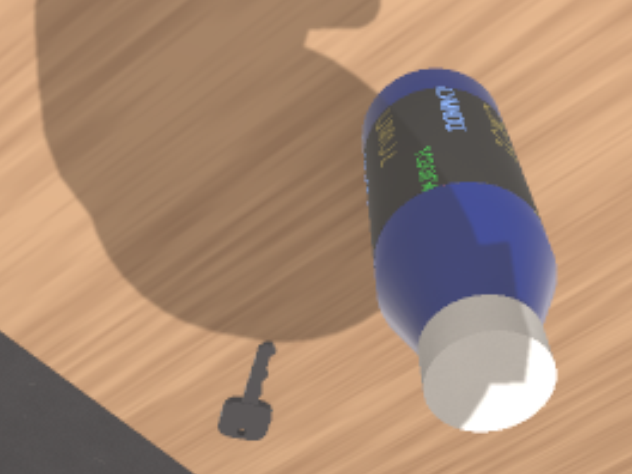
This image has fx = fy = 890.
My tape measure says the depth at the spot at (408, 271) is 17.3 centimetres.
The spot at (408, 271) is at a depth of 17.3 centimetres.
